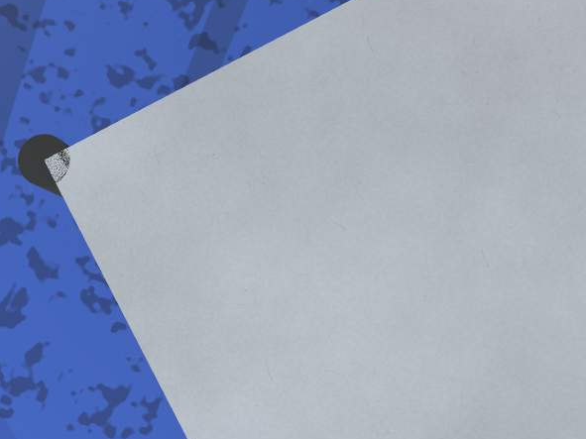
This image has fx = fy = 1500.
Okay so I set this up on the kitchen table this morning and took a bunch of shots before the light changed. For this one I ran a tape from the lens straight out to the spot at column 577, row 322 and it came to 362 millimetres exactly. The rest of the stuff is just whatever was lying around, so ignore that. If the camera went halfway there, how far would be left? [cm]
18.1 centimeters.
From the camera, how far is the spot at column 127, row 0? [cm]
68.2 centimeters.
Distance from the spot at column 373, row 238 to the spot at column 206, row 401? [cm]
5.6 centimeters.
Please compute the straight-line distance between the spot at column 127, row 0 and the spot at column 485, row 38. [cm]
34.5 centimeters.
